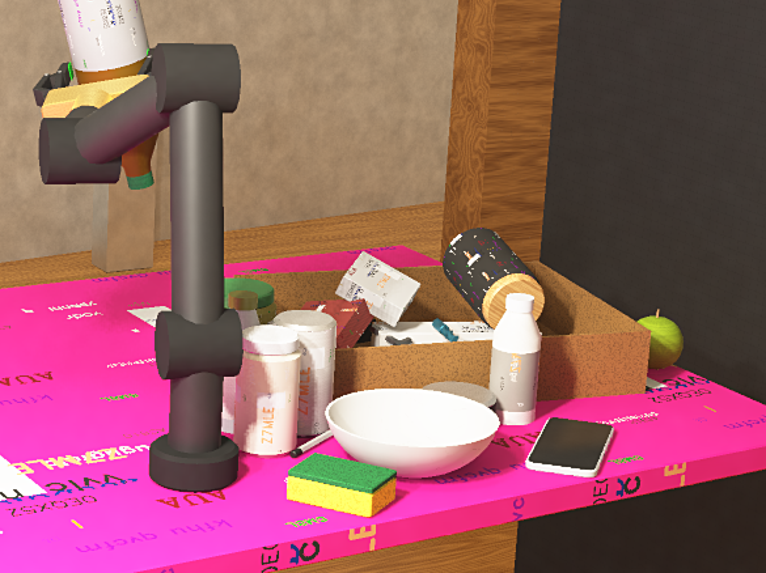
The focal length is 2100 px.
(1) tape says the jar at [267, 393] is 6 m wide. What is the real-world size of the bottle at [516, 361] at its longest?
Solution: Roughly 14 centimeters.
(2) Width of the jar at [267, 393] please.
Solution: Roughly 6 centimeters. The 6 m figure must have the wrong number or unit.
